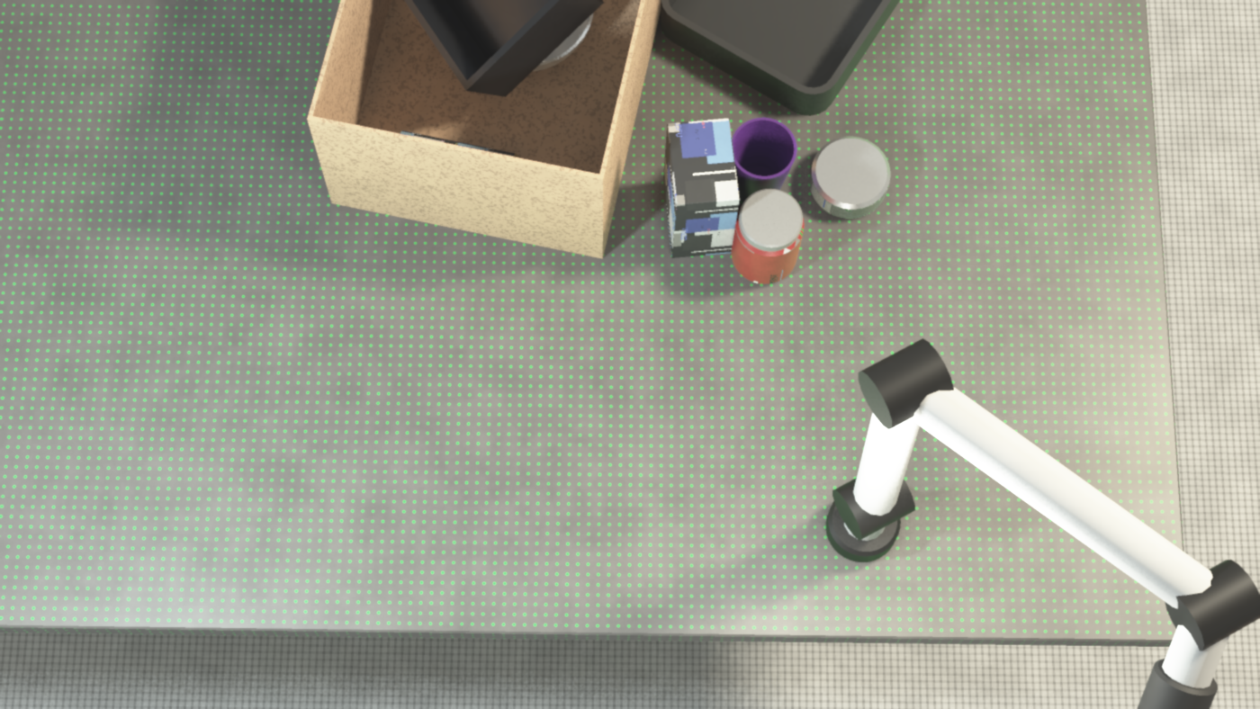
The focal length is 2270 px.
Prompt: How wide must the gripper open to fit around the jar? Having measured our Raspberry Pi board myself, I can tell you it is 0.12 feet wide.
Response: 0.2 feet, roughly.

